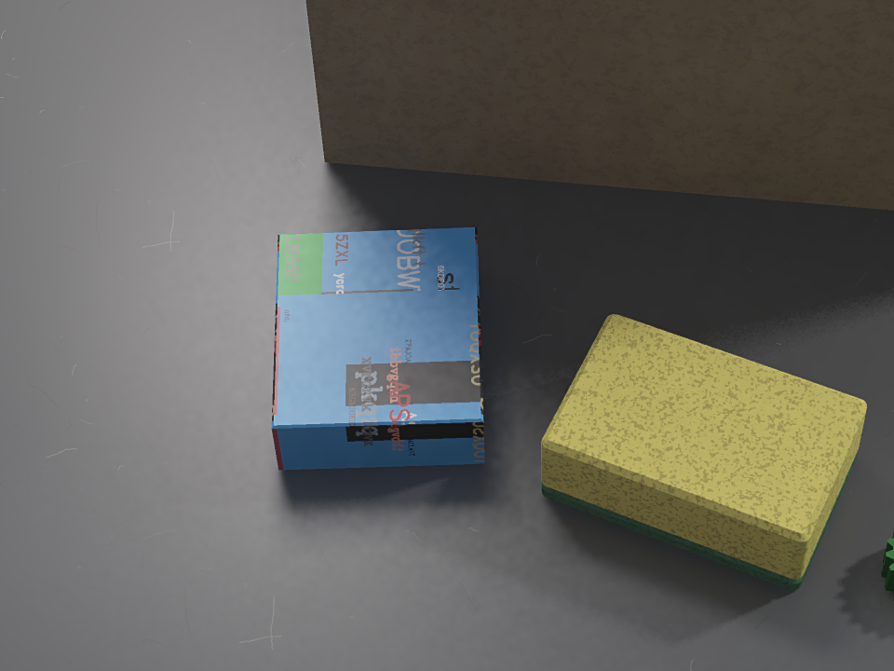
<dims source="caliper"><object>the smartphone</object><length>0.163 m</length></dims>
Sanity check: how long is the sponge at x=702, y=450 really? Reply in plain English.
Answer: Looks like 0.095 m.
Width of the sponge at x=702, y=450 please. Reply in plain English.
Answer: Maybe 0.067 m.
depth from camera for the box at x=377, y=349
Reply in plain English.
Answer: Looks like 0.785 m.
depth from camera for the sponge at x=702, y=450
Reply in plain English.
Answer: Approximately 0.745 m.
